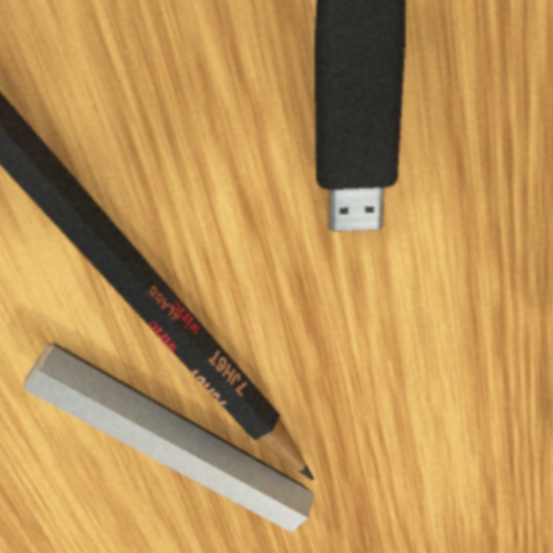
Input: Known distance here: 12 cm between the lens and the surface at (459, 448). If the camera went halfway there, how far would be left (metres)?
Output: 0.06
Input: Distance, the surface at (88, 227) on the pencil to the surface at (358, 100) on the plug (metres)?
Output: 0.041
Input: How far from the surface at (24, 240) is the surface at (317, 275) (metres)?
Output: 0.046
